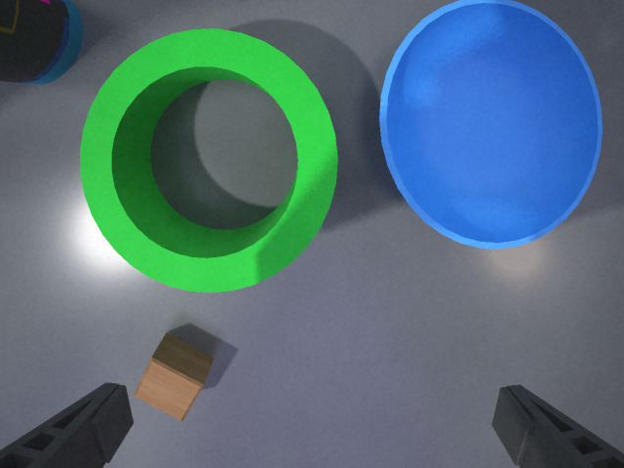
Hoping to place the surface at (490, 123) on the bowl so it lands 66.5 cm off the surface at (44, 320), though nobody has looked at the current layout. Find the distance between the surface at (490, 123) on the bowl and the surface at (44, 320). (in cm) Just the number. 28.3
